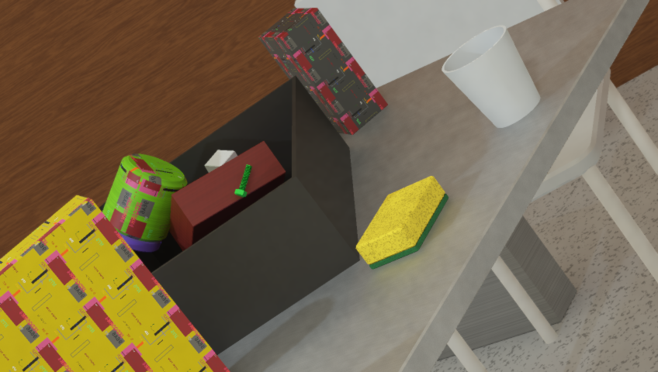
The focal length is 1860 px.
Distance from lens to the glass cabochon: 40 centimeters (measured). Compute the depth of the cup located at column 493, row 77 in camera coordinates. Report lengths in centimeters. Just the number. 206
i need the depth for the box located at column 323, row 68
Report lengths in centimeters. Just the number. 243
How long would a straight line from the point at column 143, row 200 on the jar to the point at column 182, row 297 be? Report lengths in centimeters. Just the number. 26
